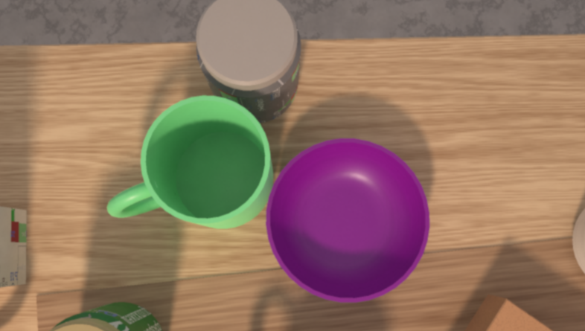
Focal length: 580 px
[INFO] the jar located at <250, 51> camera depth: 0.353 m
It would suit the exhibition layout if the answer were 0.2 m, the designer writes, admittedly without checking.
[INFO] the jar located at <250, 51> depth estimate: 0.353 m
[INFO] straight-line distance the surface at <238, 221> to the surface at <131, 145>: 0.119 m
